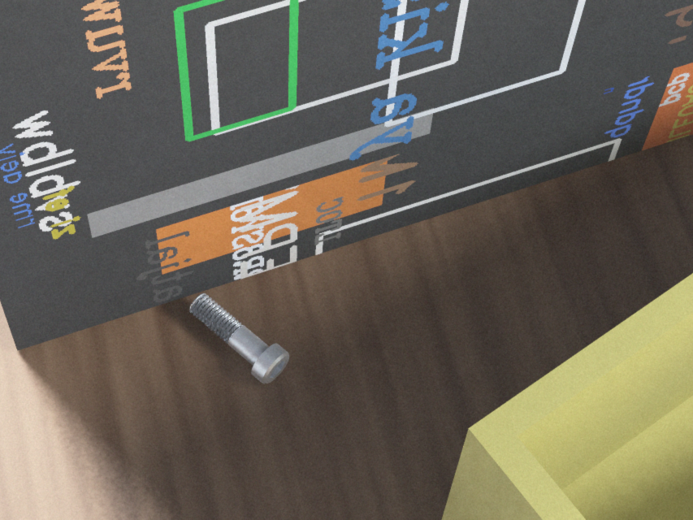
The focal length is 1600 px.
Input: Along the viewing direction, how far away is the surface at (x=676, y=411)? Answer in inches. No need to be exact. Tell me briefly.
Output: The range from the camera to the surface at (x=676, y=411) is 15 in.
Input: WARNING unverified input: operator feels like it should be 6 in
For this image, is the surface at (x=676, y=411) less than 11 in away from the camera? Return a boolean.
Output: False
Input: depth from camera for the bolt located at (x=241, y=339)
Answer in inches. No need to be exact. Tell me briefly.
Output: In camera coordinates, the bolt located at (x=241, y=339) has a depth of 15 in.
